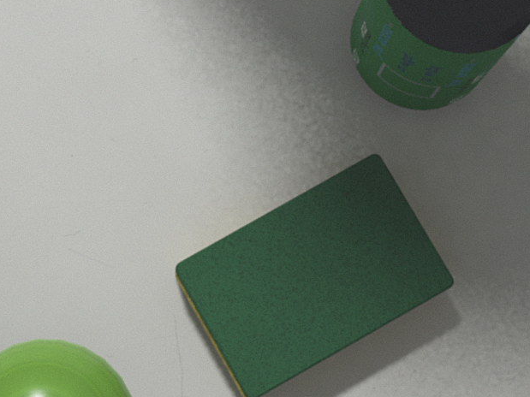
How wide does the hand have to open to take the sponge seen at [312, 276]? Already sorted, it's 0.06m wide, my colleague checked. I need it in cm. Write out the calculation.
Real size = 6.0 cm (given)
So the width is 6.0 cm.
